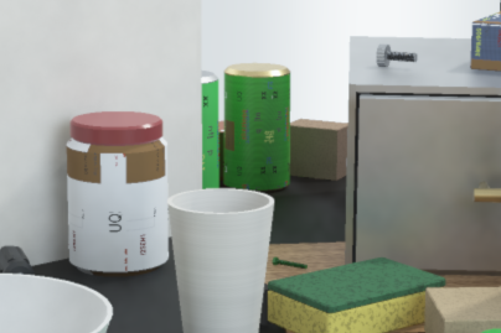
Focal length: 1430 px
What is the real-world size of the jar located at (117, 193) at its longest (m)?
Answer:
0.132 meters.
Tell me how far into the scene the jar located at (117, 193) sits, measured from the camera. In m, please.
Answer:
1.106 meters.
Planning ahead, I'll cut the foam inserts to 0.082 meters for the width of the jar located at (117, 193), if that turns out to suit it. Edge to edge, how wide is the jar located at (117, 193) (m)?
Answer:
0.076 meters.
